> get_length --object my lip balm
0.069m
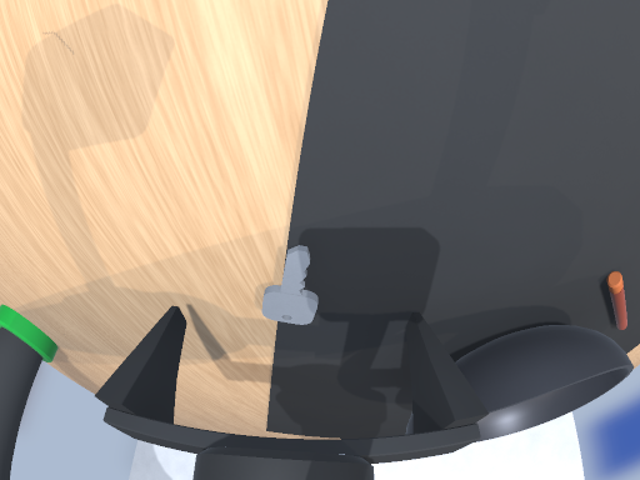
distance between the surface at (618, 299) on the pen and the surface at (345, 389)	0.179m
